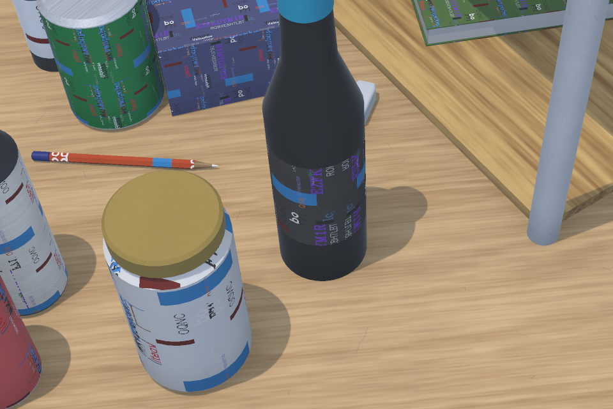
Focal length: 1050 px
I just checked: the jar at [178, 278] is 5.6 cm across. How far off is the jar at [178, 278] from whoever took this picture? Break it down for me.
Actual span = 5.6 cm (from the question)
Edges: (117, 293), (239, 268)
Apparent span = √((239 - 117)² + (293 - 268)²) = 125 px
Distance from the camera = focal length × actual span / apparent span = 1050 × 5.6 / 125 = 47.0 cm
